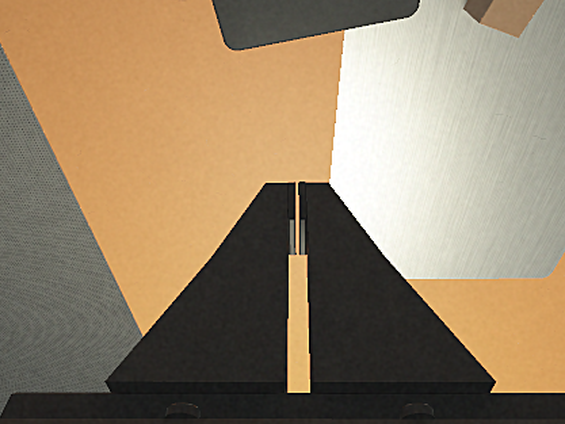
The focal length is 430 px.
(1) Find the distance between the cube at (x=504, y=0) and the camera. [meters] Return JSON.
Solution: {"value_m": 0.275}
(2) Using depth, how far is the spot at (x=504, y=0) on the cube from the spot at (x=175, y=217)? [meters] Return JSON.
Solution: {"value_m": 0.347}
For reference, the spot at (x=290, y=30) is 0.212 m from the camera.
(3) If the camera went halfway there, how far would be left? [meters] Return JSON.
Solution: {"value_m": 0.106}
